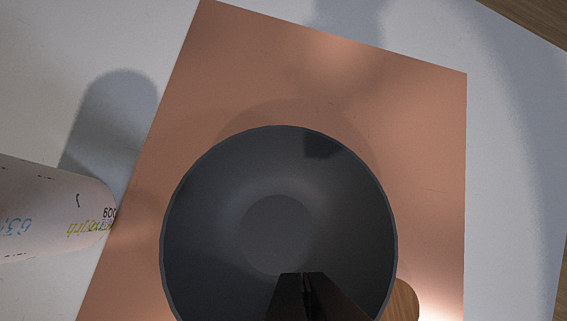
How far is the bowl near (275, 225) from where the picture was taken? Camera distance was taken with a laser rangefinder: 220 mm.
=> 220 mm
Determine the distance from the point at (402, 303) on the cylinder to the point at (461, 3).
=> 381 mm
